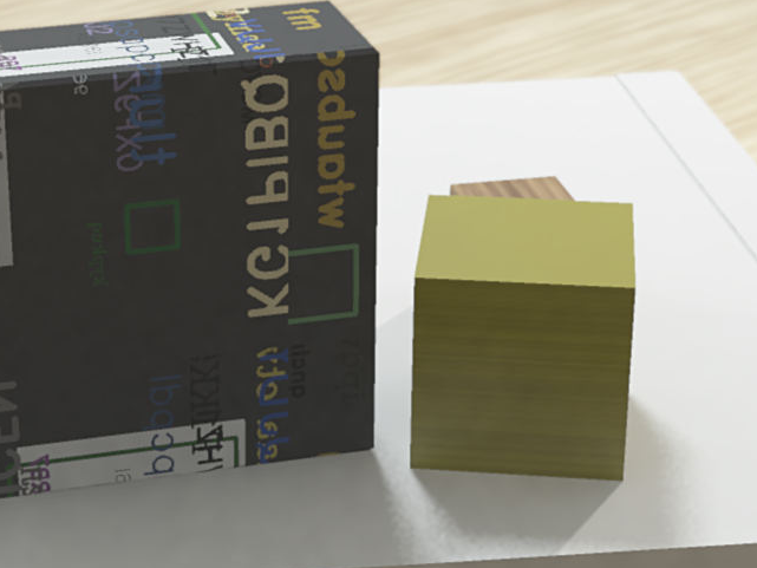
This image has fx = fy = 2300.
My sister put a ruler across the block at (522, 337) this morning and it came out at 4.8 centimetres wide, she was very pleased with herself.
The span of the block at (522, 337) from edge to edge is 4.8 centimetres.
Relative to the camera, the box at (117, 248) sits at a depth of 49.9 centimetres.
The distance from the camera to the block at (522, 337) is 50.9 centimetres.
